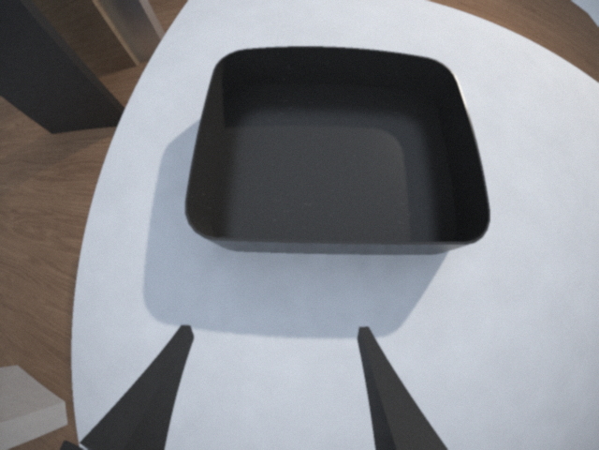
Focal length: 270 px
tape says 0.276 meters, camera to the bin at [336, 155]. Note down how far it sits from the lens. It's 0.276 meters away.
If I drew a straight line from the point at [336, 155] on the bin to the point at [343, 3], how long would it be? It comes to 0.305 meters.
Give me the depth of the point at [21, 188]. 1.176 meters.
